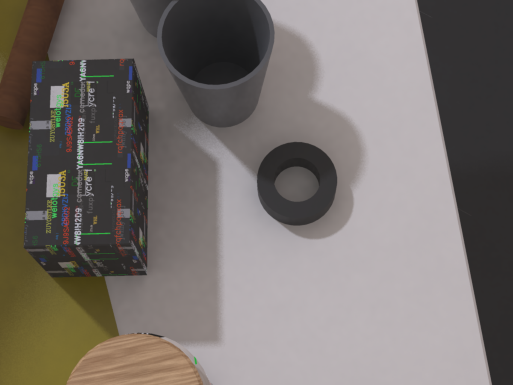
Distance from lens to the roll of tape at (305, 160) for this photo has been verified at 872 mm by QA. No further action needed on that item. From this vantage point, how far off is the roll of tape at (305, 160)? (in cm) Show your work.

Depth = 87.2 cm (given)
There's nothing to calculate: the depth is 87.2 cm.
